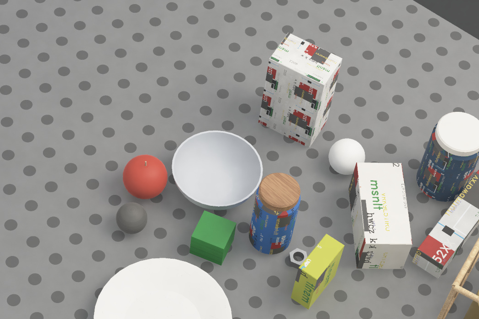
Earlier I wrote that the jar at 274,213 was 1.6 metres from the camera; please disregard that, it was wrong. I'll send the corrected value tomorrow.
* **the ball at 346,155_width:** 0.05 metres
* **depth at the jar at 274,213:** 1.79 metres
